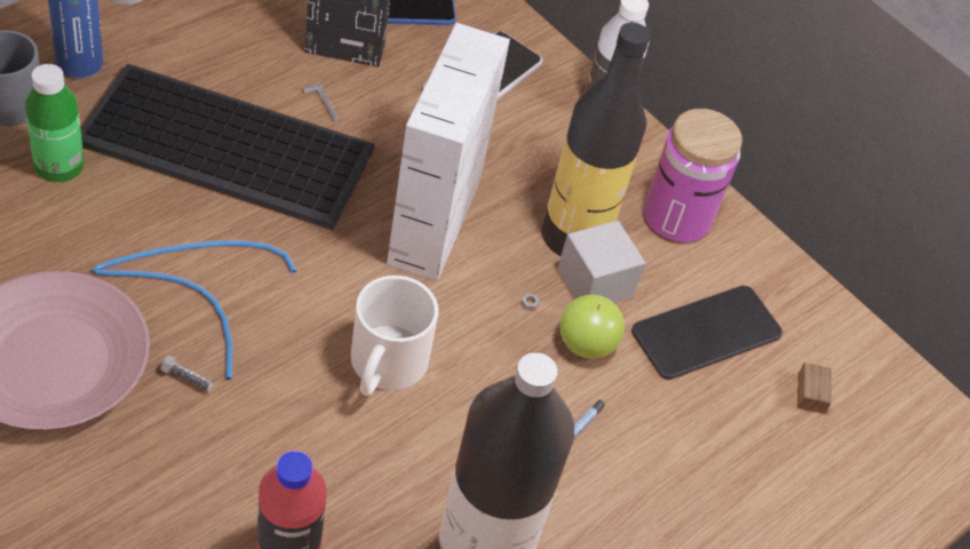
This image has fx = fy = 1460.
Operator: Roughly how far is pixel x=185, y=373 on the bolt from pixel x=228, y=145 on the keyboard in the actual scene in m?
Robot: 0.3 metres
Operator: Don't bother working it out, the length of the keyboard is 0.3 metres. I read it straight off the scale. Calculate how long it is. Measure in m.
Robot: 0.3 metres
